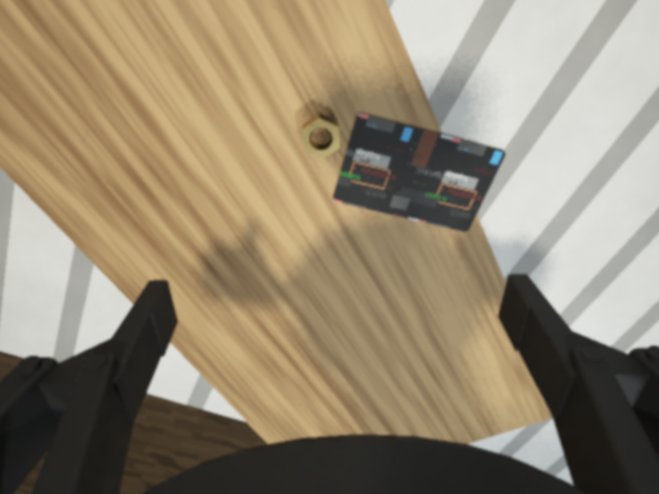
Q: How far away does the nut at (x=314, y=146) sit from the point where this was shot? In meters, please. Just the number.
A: 0.235
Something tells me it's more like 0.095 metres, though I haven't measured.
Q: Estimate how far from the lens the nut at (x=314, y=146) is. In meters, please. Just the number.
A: 0.235
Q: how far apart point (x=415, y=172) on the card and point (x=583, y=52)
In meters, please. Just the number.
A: 0.099
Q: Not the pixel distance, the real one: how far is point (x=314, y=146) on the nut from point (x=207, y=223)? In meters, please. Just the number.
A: 0.084
